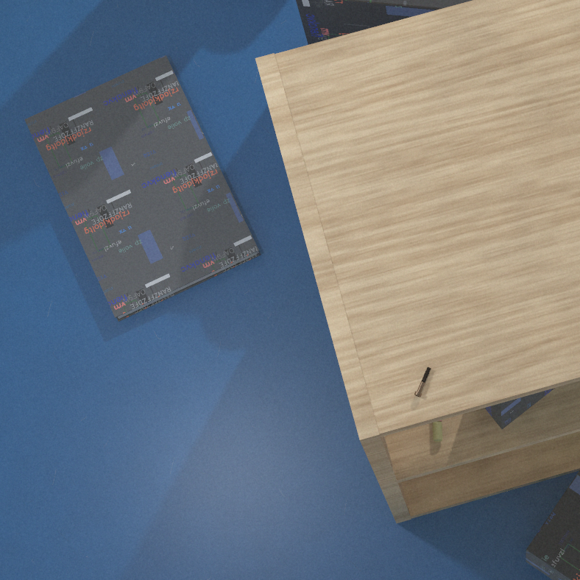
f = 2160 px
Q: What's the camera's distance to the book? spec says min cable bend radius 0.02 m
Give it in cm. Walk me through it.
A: Physical span: about 13.5 cm
Edges: (70, 221), (213, 154)
Span in the image = sqrt((213 - 70)^2 + (221 - 154)^2) = 158 px
Distance = focal length * physical span / span in the image = 2160 * 13.5 / 158 = 184.6 cm
